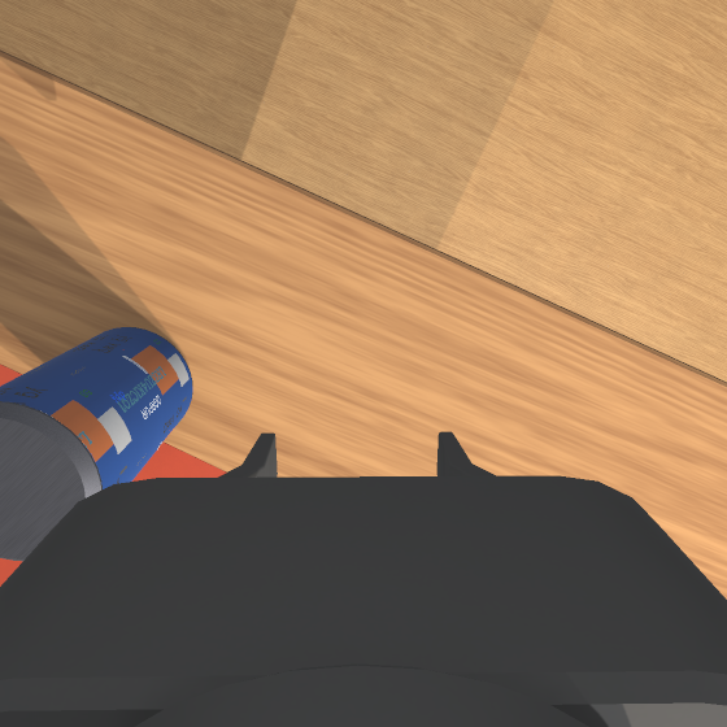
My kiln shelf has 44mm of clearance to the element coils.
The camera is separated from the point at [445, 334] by 303mm.
